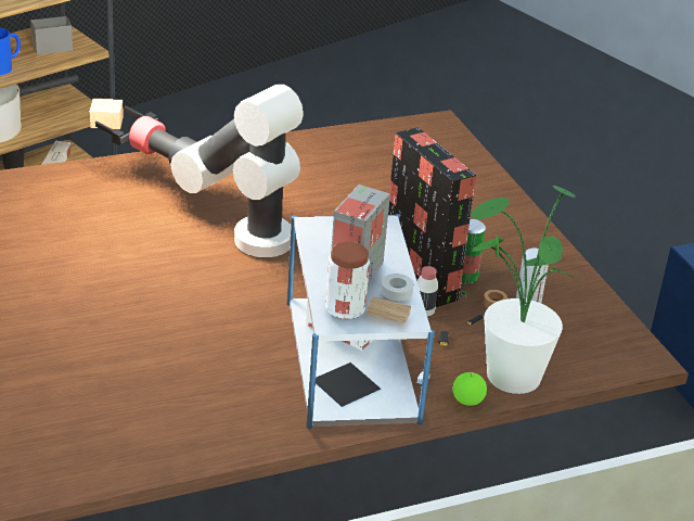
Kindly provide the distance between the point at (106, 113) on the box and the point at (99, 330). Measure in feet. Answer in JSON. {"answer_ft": 2.1}
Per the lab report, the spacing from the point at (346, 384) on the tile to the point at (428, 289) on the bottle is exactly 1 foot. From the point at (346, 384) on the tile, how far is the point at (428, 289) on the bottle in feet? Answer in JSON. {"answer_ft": 1}
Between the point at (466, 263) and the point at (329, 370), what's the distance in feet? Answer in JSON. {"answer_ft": 1.4}
